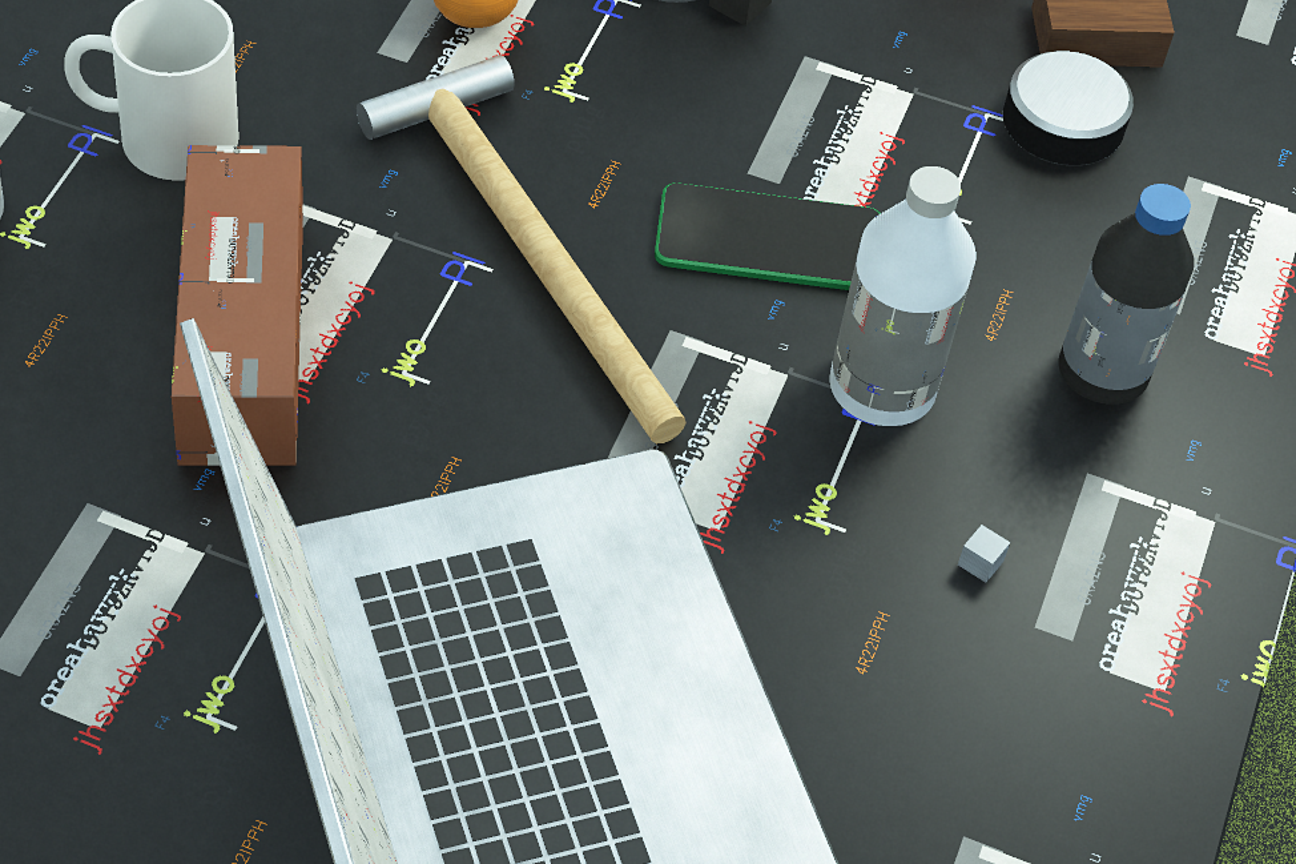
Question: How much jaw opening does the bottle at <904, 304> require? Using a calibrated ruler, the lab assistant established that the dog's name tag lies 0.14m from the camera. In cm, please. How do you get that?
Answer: Depth ≈ 154.2 cm
Edge pixels: (852, 280), (961, 311)
Apparent size = √((961 - 852)² + (311 - 280)²) = 113 px
Focal length ≈ 2540 px
Physical size = depth × apparent size / focal length = 154.2 × 113 / 2540 = 6.9 cm
